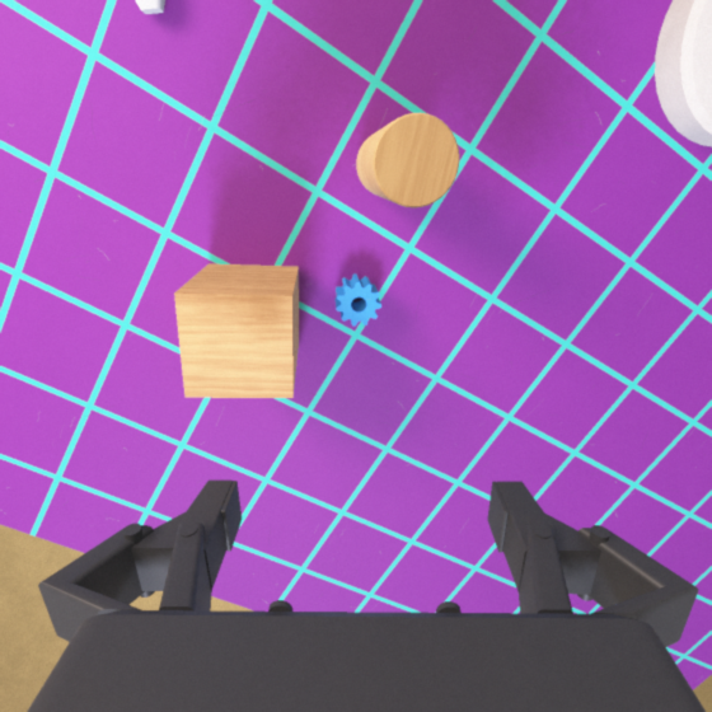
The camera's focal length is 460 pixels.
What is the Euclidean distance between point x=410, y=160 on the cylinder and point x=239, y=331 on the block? The distance is about 9.3 centimetres.
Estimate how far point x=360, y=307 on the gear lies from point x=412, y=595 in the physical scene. Around 22.8 centimetres, point to point.
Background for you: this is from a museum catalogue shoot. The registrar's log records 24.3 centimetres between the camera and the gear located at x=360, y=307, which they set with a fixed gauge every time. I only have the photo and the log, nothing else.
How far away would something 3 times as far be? It works out to 72.9 centimetres.
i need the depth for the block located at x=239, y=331 19 centimetres from the camera.
